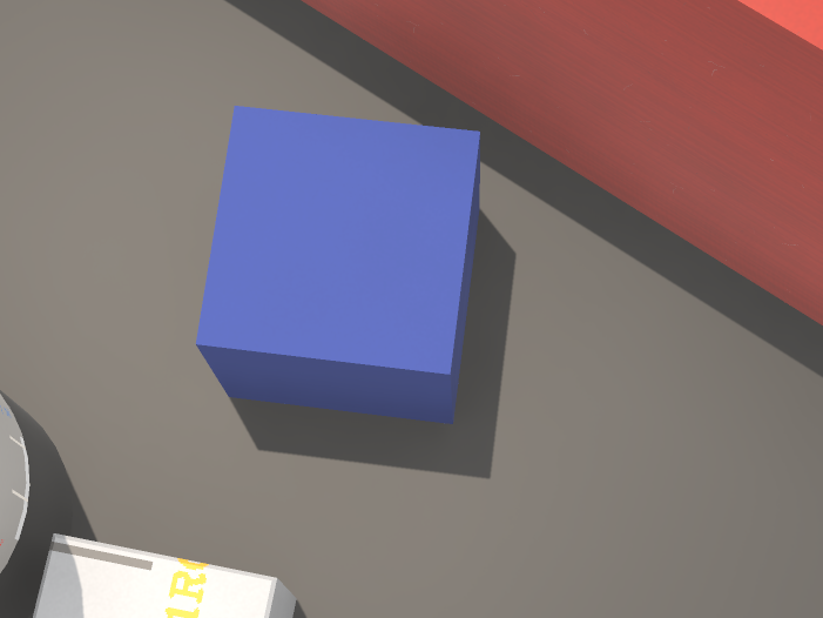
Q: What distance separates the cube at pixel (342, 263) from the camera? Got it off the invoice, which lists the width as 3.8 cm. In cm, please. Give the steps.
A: True span = 3.8 cm, as given
Endpoints: (211, 246), (470, 278)
Apparent span = sqrt((470 - 211)**2 + (278 - 246)**2) = 261 px
Focal length ~ 1830 px
Depth = focal length * true span / apparent span = 1830 * 3.8 / 261 = 26.6 cm
